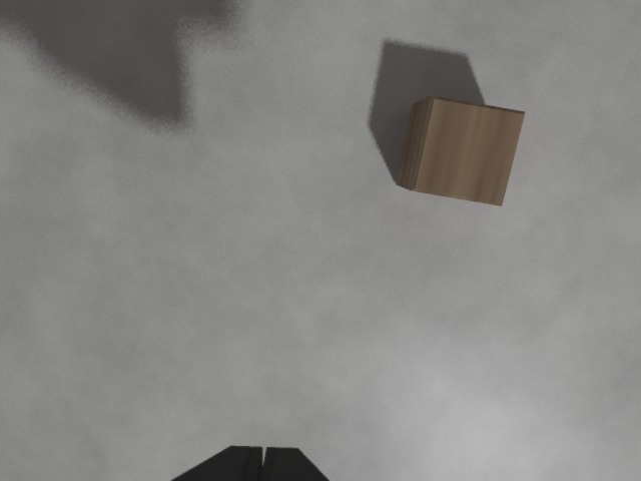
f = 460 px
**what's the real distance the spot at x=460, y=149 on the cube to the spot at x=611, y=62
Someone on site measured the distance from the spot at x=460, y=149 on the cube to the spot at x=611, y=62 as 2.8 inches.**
2.8 inches

